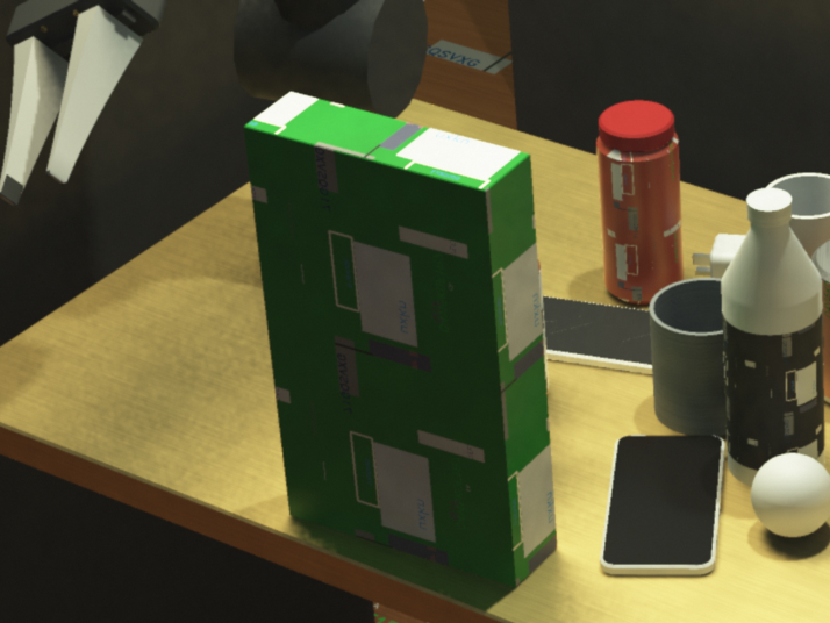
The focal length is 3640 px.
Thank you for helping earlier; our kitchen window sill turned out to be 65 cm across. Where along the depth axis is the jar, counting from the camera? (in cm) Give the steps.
Physical span ≈ 15.2 cm
Edge pixels: (635, 101), (644, 302)
Span in the image = sqrt((644 - 635)^2 + (302 - 101)^2) = 201 px
Distance = focal length * physical span / span in the image = 3640 * 15.2 / 201 = 275.3 cm
